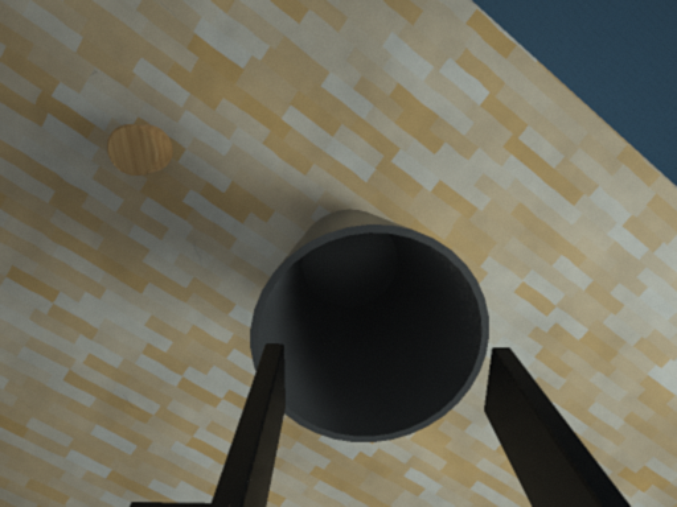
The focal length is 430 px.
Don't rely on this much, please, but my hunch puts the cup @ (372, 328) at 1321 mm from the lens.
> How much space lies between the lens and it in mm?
~246 mm.
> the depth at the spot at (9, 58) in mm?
~226 mm.
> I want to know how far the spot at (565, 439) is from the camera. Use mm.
~95 mm.
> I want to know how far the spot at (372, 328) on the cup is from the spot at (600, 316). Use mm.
~160 mm.
